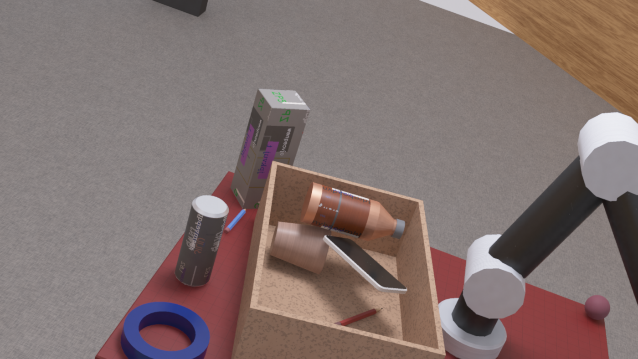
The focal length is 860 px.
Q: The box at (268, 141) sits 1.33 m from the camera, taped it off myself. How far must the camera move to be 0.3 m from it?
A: That would be 1.03 m.
